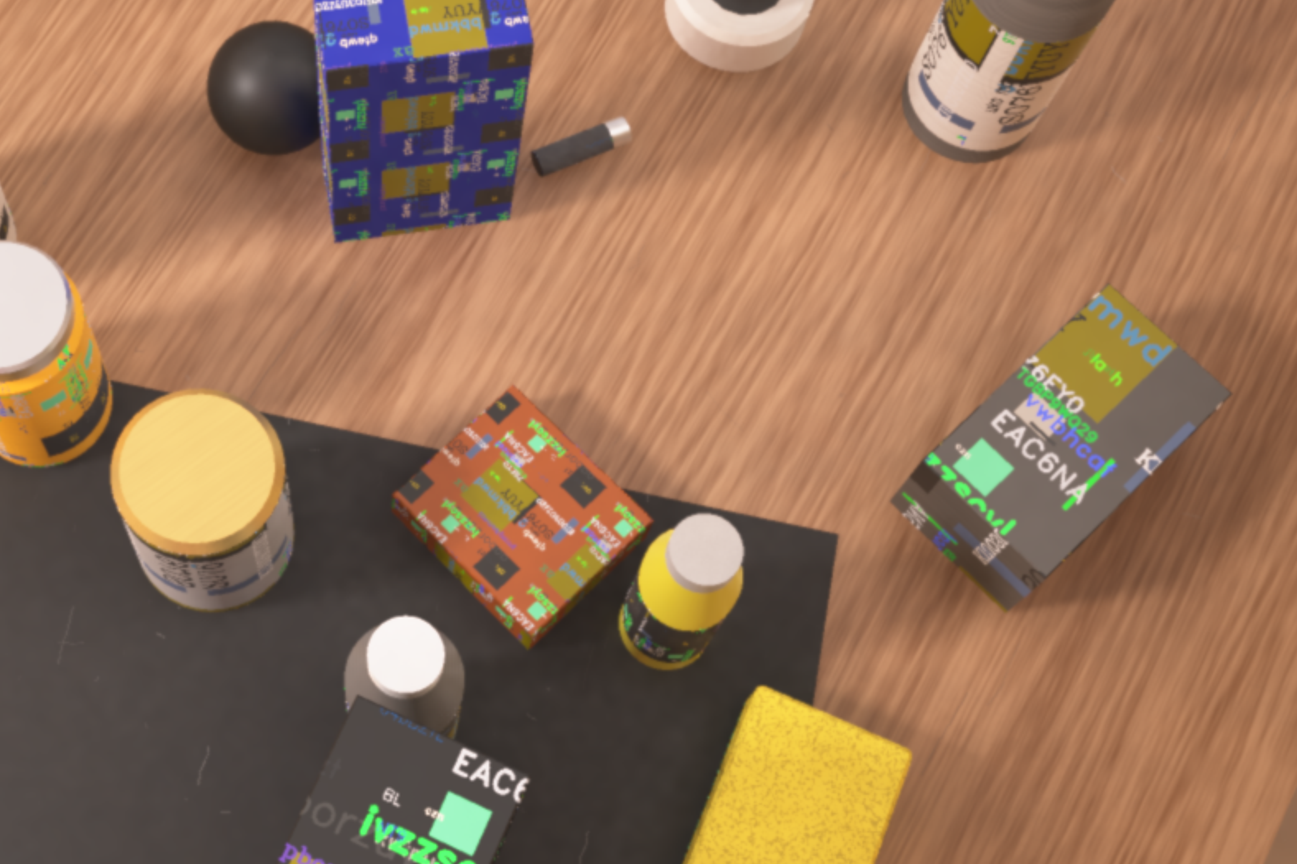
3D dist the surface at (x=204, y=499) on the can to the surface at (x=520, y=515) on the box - 161 mm
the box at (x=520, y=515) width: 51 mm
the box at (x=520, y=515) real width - 51 mm
